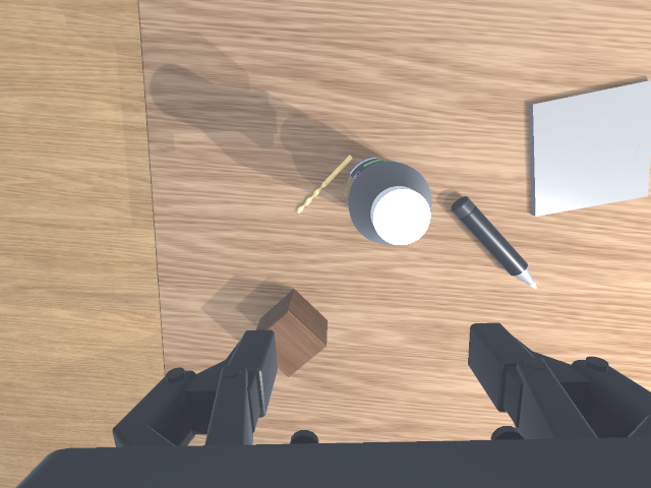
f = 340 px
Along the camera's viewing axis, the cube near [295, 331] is 29.2 cm out.
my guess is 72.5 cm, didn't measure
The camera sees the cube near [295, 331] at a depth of 29.2 cm.
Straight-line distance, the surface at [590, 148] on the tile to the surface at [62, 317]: 165 cm.
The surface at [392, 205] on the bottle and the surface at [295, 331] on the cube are 16.1 cm apart.
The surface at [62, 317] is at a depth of 131.4 cm.
